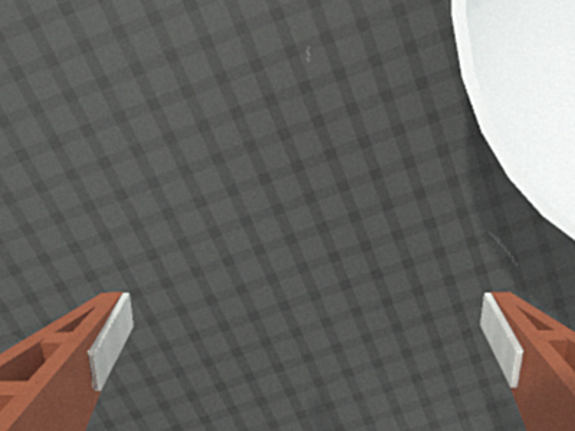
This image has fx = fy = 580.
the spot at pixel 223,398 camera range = 23.6 centimeters.
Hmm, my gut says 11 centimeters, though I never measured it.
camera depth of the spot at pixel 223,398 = 23.6 centimeters.
